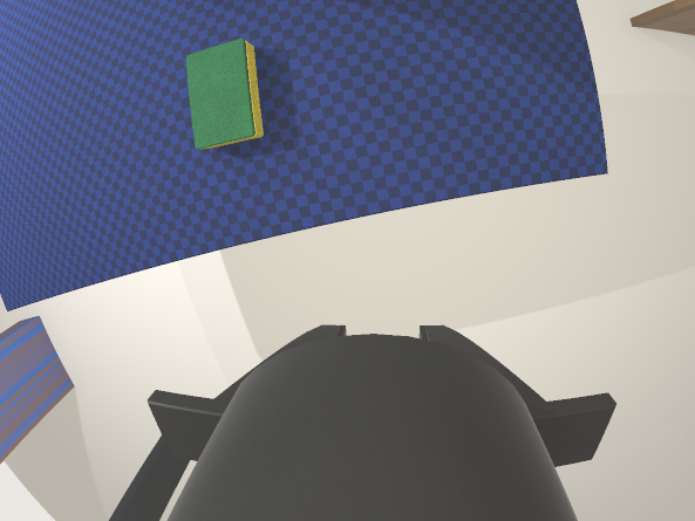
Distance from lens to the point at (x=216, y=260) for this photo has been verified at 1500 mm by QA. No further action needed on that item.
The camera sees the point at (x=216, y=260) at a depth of 1500 mm.
